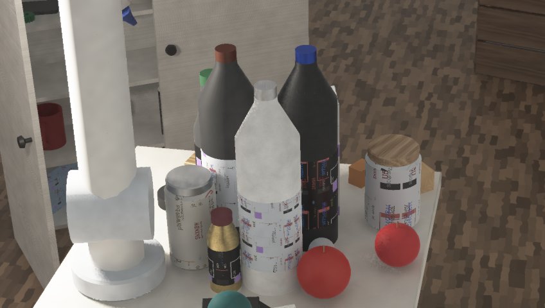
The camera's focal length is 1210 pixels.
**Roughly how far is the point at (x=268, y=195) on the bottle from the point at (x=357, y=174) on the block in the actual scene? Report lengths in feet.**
~1.1 ft.

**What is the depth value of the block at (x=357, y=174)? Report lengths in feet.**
~6.4 ft.

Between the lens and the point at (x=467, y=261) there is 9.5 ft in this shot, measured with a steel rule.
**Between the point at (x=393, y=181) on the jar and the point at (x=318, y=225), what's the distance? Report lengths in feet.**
~0.4 ft.

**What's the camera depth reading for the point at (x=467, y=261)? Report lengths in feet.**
9.5 ft.

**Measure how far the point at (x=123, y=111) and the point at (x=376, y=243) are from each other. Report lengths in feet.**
~1.4 ft.

